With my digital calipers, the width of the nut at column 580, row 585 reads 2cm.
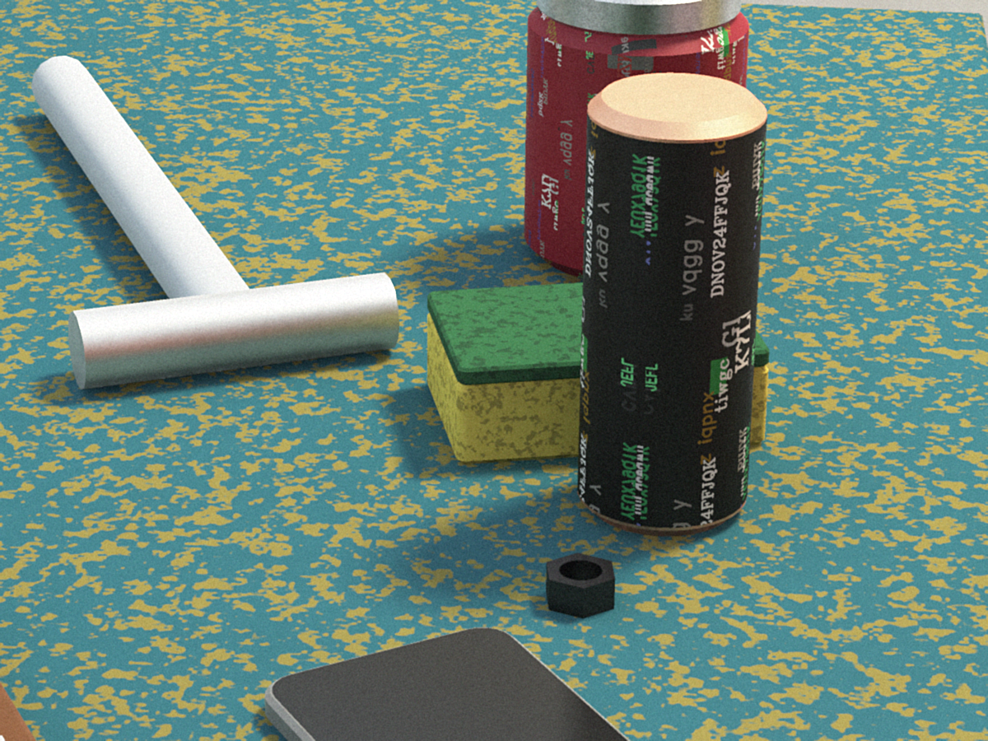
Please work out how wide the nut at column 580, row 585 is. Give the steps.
Actual span ≈ 2.0 cm (as stated)
So the width is 2.0 cm.
